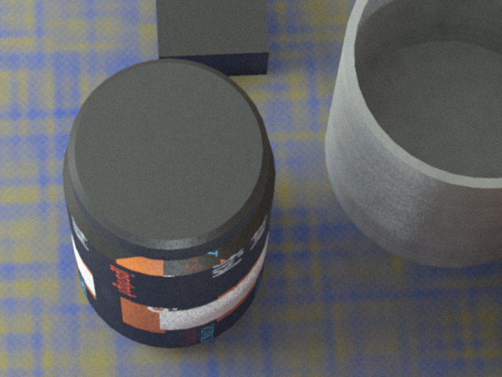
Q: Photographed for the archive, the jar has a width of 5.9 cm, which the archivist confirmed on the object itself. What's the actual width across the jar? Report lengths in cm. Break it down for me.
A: Actual span = 5.9 cm (from the question)
There's nothing to calculate: the width is 5.9 cm.
